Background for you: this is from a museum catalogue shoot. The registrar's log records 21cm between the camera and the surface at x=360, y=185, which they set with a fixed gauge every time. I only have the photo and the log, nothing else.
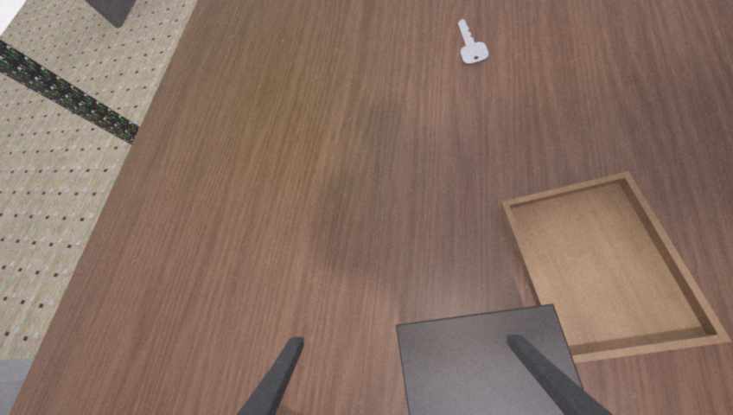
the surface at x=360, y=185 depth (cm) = 21
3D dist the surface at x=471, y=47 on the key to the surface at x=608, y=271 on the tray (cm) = 18
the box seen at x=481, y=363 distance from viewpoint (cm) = 11
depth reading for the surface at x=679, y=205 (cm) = 15
